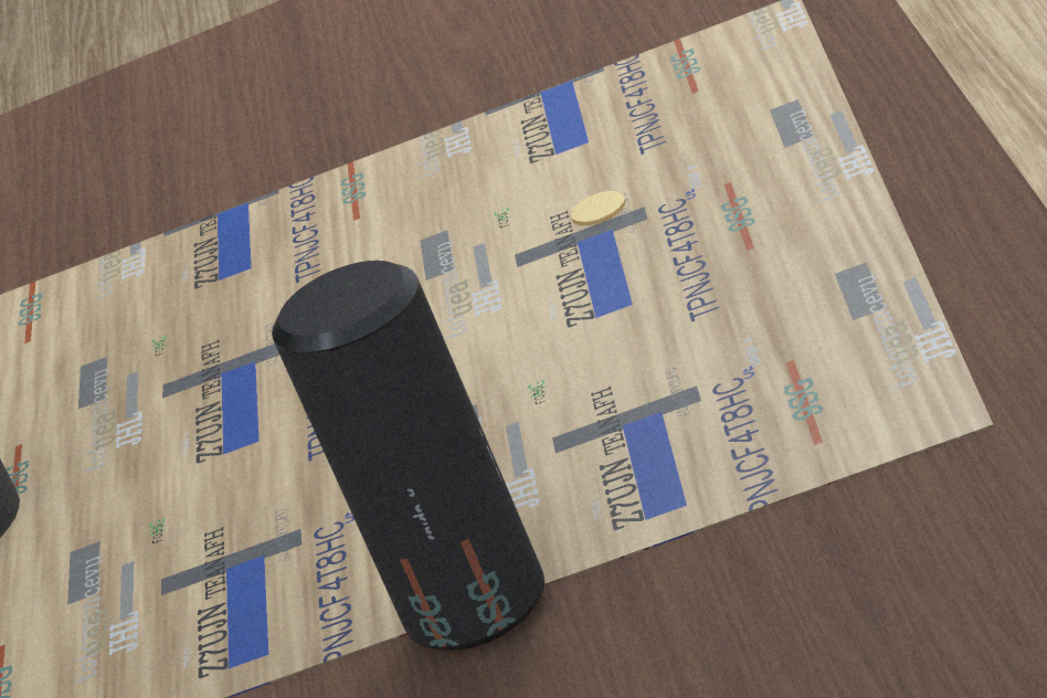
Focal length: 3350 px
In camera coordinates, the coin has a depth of 1416 millimeters.
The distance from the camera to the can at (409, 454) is 1127 millimeters.
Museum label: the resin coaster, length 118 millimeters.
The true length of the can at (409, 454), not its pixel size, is 140 millimeters.
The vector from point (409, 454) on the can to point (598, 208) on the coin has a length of 317 millimeters.
